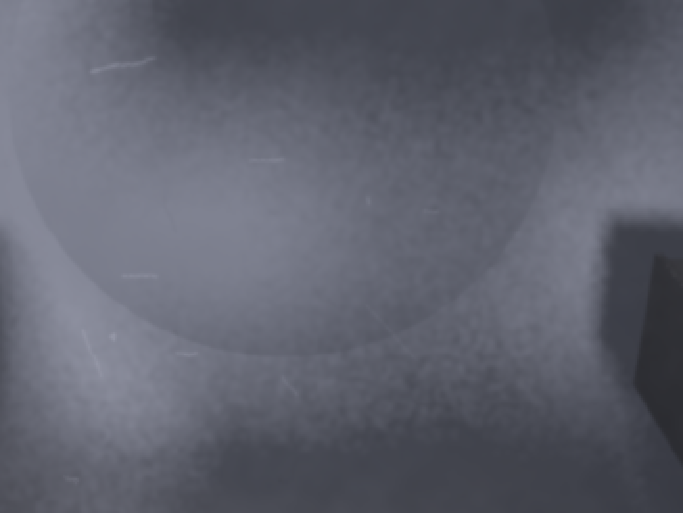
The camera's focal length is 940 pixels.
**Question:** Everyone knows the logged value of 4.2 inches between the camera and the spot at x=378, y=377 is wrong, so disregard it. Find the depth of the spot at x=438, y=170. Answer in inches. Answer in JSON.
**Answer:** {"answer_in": 5.1}

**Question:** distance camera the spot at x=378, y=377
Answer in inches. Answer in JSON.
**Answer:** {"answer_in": 5.6}

